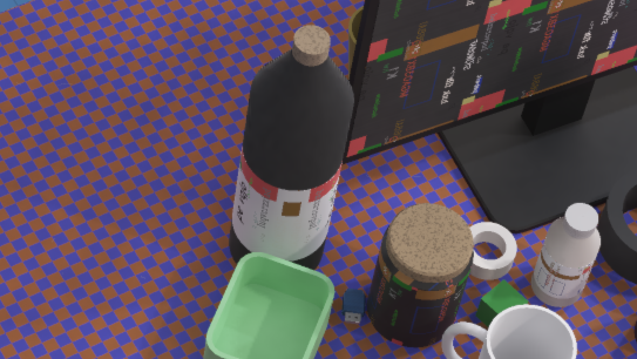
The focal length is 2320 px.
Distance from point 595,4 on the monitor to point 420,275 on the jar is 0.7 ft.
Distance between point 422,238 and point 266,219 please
0.3 ft

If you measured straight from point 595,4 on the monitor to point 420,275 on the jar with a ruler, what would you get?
0.7 ft

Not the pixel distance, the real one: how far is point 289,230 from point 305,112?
0.4 ft

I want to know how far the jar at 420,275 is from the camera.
4.8 ft

